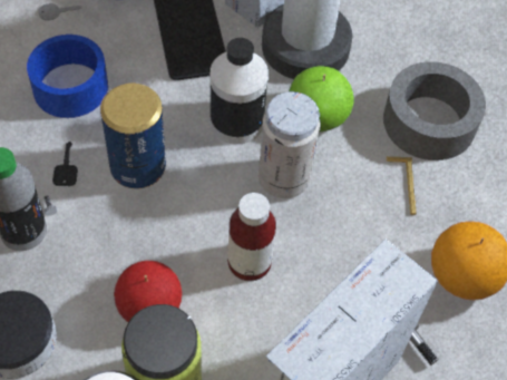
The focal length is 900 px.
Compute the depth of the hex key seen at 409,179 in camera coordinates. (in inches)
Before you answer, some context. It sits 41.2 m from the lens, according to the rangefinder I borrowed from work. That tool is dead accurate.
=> It looks closer to 41.2 inches, so I'd double-check that 41.2 m.
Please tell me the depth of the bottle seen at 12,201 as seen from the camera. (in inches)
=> It's about 36.1 inches away.
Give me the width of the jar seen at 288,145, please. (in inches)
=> Maybe 2.2 inches.
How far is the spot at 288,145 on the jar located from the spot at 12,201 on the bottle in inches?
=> That's roughly 11.4 inches.
